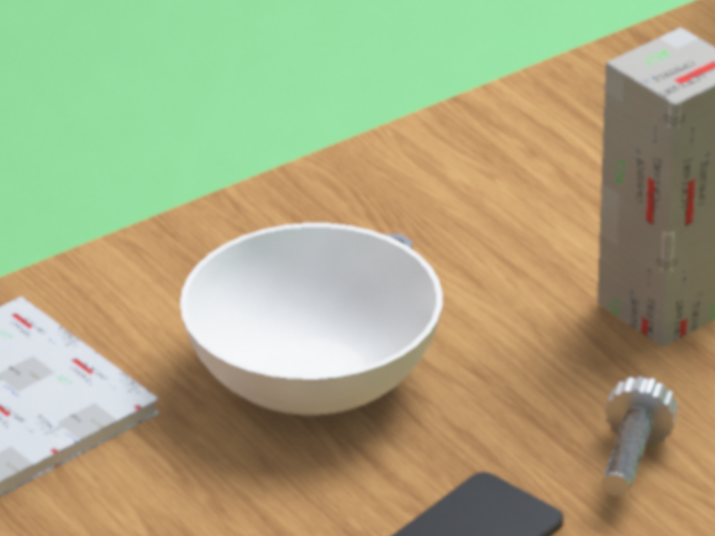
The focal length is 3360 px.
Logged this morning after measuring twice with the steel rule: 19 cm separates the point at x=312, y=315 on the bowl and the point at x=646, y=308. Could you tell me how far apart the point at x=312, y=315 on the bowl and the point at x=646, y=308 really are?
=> No need to estimate: it's 19 cm.
